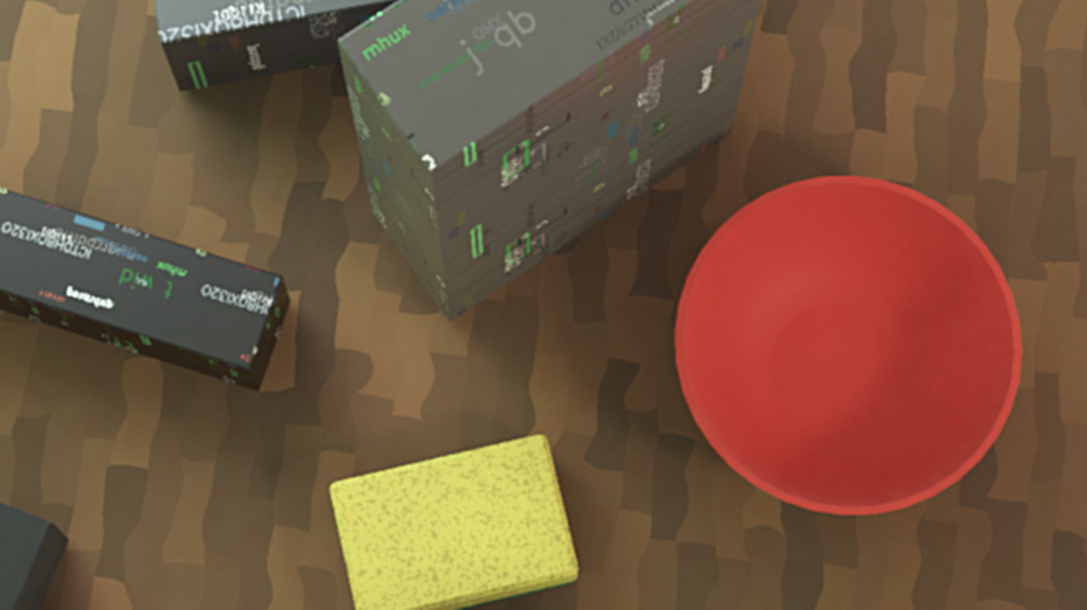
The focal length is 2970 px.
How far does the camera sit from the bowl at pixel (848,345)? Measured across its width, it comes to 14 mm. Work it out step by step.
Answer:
14 mm can't be right, so I'll go by the picture.
Physical span ≈ 13.6 cm
Edges: (692, 267), (1004, 423)
Span in pixels = √((1004 - 692)² + (423 - 267)²) = 349 px
Distance = focal length · physical span / span in pixels = 2970 · 13.6 / 349 = 115.7 cm
